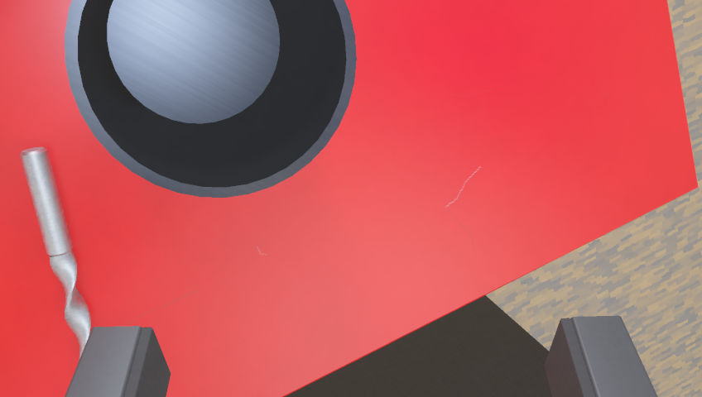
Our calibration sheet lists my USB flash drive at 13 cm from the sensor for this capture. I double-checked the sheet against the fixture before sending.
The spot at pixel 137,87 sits 26 cm from the camera.
